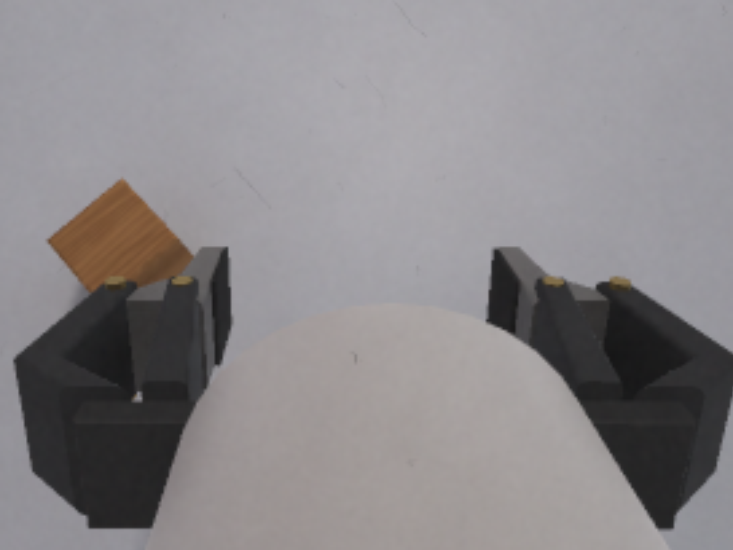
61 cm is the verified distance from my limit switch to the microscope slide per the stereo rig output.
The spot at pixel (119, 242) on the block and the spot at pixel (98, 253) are 0.8 cm apart.
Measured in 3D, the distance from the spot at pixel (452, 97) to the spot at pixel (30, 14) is 19.1 cm.
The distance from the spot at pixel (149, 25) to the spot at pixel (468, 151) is 14.9 cm.
